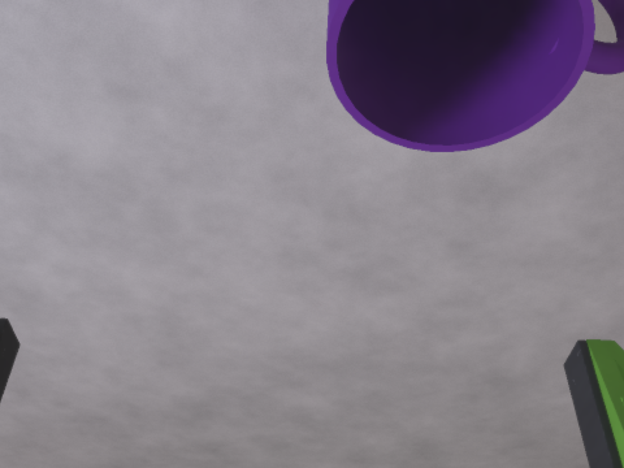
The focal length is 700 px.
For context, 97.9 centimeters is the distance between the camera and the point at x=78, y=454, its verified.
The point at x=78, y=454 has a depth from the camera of 97.9 centimeters.
